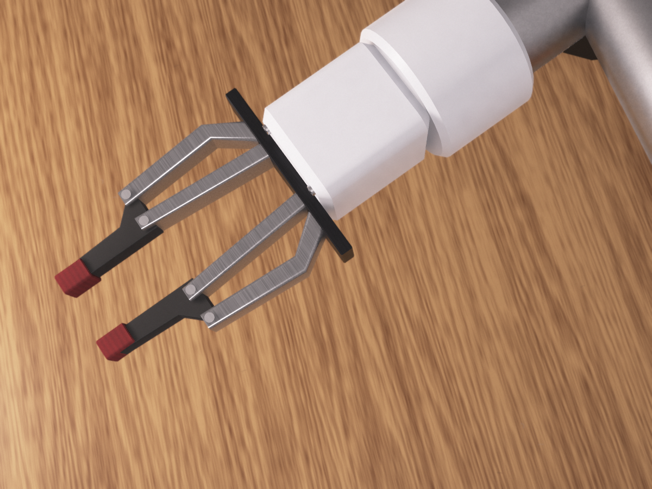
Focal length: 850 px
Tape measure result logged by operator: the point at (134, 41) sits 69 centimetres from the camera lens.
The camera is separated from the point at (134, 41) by 69 centimetres.
